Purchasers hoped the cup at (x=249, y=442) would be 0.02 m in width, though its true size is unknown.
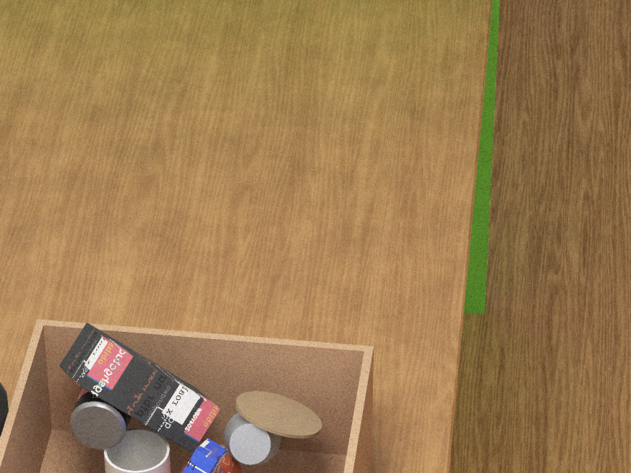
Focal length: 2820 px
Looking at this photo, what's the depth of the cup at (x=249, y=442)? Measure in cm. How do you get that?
Physical span ≈ 6.3 cm
Endpoints: (225, 430), (273, 456)
Apparent span = √((273 - 225)² + (456 - 430)²) = 55 px
Depth = focal length × physical span / apparent span = 2820 × 6.3 / 55 = 323.0 cm
